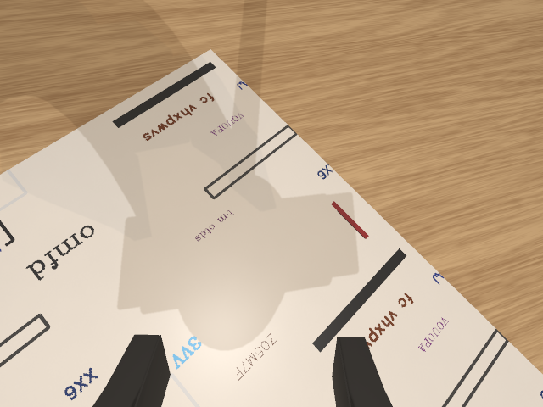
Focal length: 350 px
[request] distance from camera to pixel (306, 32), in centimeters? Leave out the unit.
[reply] 26.2
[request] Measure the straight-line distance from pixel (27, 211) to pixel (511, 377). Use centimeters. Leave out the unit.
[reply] 27.8
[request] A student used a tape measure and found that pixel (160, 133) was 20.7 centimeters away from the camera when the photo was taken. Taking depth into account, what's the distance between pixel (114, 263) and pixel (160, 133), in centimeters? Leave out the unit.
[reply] 7.8
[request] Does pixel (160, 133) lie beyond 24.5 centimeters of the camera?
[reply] No.
